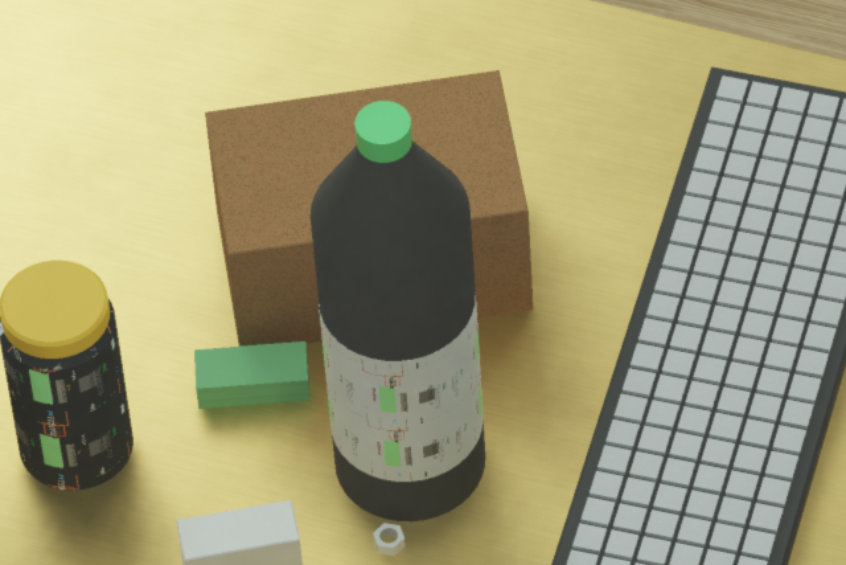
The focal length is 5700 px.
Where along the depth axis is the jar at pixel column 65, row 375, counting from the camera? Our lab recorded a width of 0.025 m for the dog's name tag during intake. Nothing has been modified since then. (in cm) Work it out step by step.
Physical span ≈ 6.6 cm
Opposite edges: (7, 384), (121, 365)
Span in pixels = sqrt((121 - 7)^2 + (384 - 365)^2) = 116 px
Distance from the camera = focal length * physical span / span in pixels = 5700 * 6.6 / 116 = 324.3 cm
